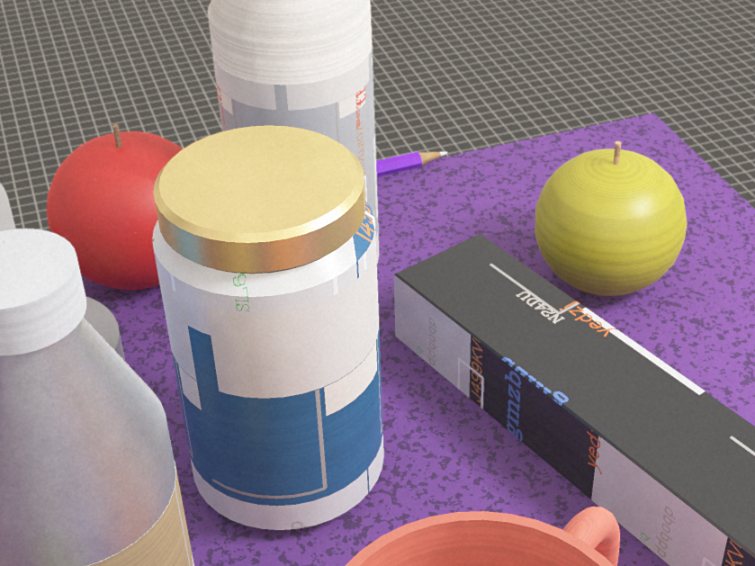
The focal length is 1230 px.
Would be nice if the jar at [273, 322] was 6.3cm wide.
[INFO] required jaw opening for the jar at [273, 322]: 6.8cm
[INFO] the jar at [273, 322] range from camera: 37.8cm
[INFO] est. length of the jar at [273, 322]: 14.1cm
